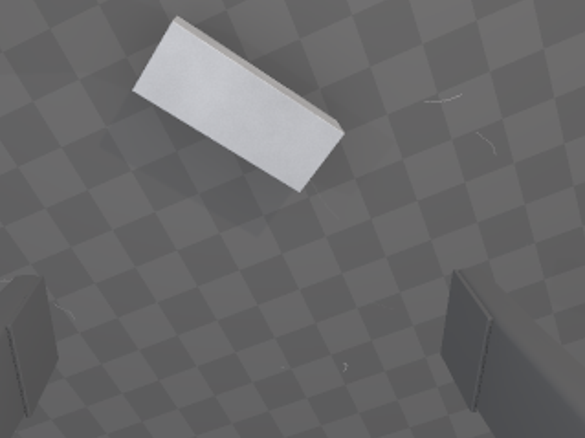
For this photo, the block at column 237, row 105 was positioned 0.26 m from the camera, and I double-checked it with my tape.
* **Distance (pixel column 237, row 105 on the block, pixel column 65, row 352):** 0.21 m
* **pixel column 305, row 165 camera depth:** 0.28 m
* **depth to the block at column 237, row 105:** 0.26 m
